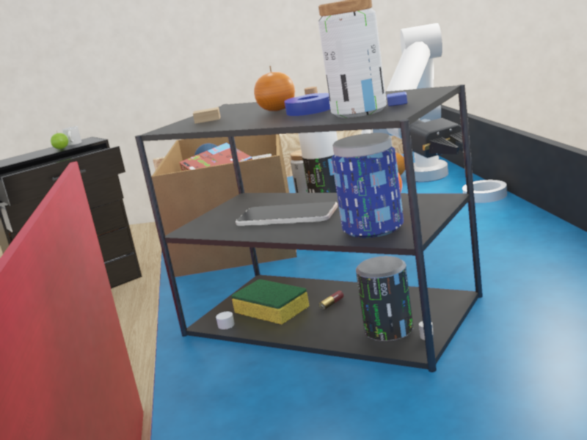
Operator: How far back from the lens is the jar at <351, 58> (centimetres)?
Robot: Roughly 87.2 centimeters from the viewpoint.
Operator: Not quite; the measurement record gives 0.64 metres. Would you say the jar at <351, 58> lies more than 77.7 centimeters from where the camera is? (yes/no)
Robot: No.
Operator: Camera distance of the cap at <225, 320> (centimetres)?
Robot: The camera is 82.9 centimeters from the cap at <225, 320>.
